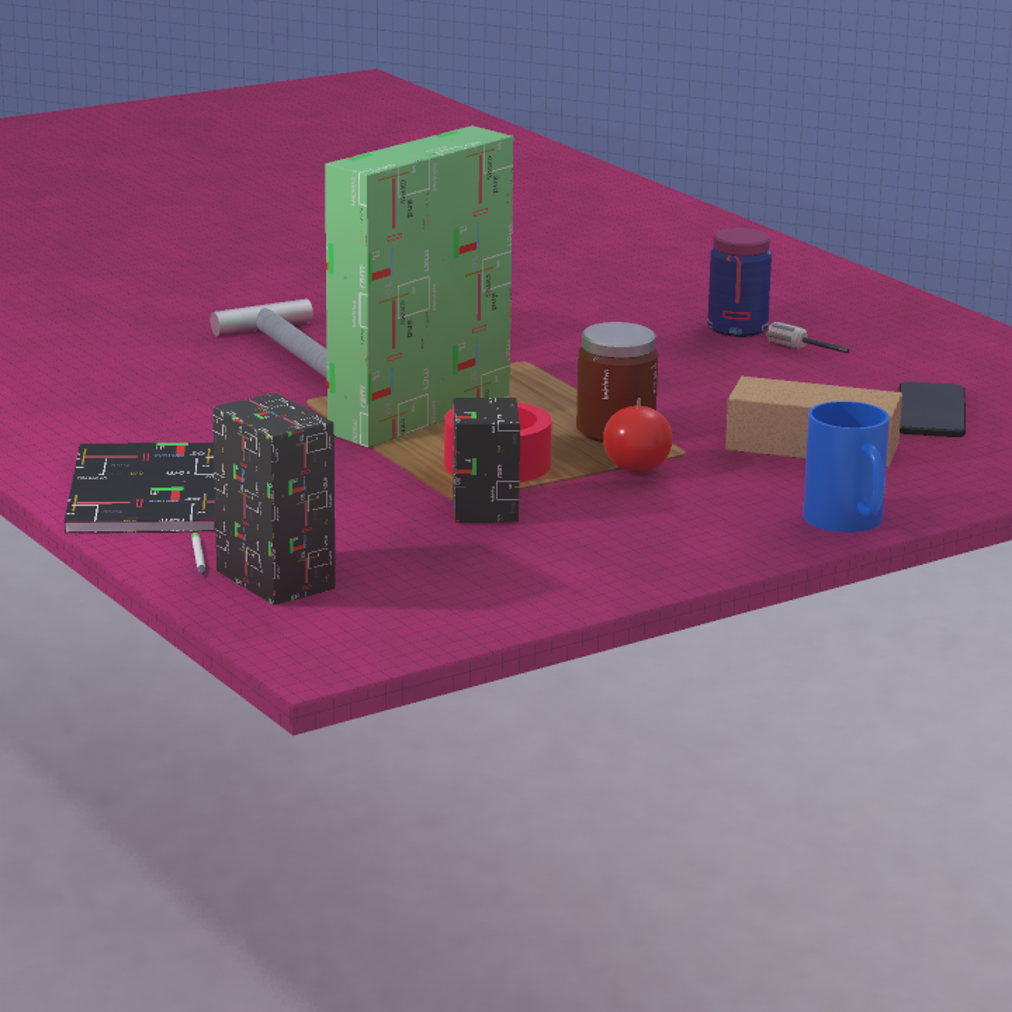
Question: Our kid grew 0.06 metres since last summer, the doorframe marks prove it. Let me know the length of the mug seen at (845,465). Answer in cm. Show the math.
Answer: Depth ≈ 280.2 cm
Edges: (841, 532), (849, 401)
Size in pixels = √((849 - 841)² + (532 - 401)²) = 131 px
Focal length ≈ 2980 px
Real size = depth · size in pixels / focal length = 280.2 · 131 / 2980 = 12.3 cm
